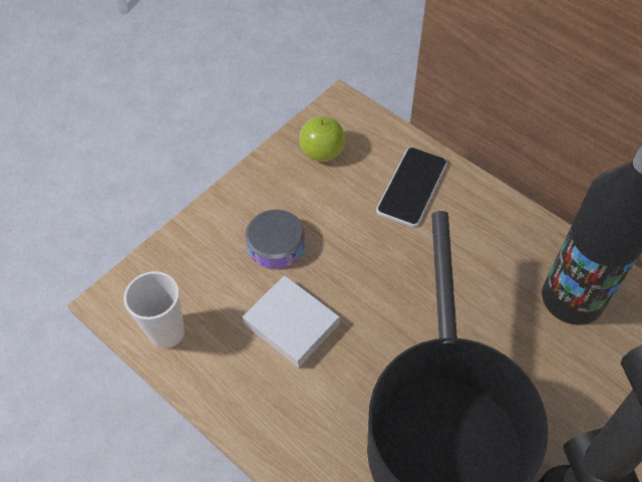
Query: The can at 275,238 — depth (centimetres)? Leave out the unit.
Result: 106.6
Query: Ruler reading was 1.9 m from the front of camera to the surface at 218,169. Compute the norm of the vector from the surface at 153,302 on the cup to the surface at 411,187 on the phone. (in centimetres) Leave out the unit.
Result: 40
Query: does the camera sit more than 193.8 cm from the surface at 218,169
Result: no
